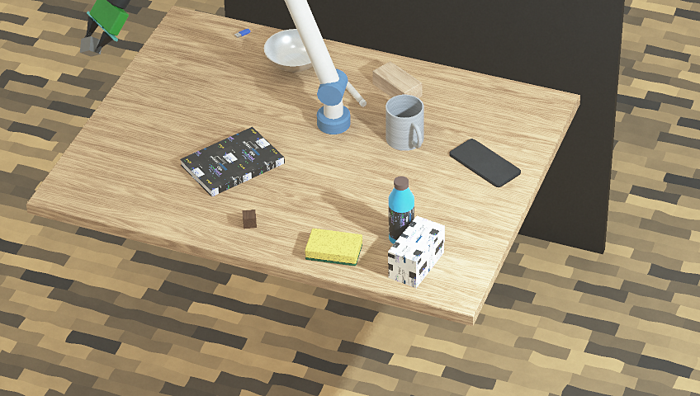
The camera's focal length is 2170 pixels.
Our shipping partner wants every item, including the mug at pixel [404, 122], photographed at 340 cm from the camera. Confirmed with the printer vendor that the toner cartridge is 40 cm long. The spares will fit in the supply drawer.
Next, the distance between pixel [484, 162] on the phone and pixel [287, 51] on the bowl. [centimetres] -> 59
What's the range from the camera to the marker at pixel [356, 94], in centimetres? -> 485
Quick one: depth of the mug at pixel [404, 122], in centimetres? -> 467
